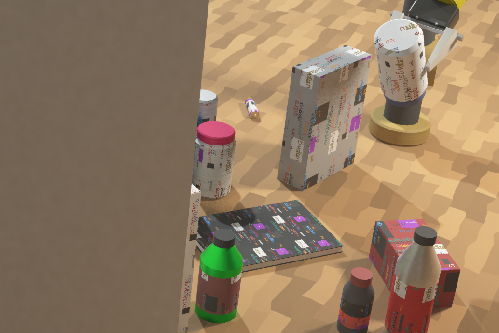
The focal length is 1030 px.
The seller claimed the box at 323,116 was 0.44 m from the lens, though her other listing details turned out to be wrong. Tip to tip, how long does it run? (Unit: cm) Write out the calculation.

Distance ~ 180.5 cm
Endpoints: (310, 186), (334, 49)
Size in the image = sqrt((334 - 310)**2 + (186 - 49)**2) = 139 px
True size = distance * size in the image / focal length = 180.5 * 139 / 1030 = 24.4 cm
